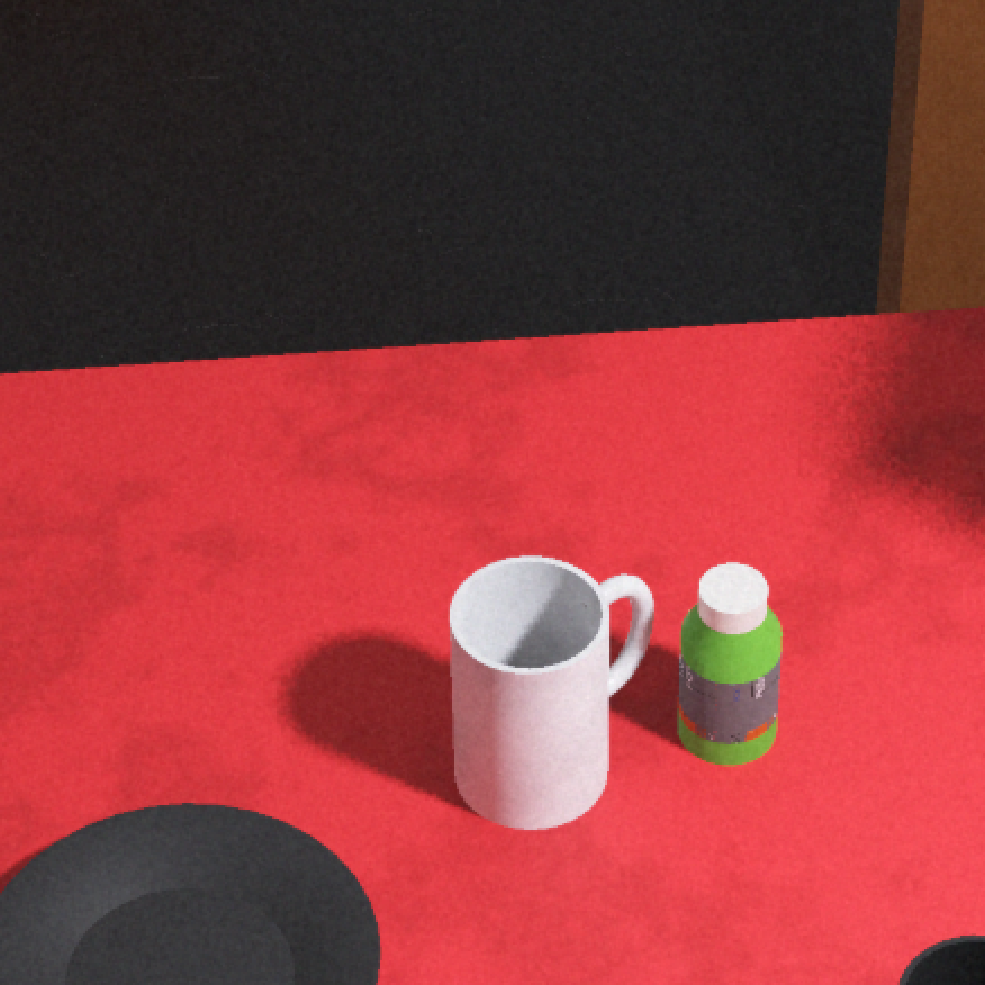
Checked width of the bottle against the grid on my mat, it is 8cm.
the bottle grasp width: 8cm.
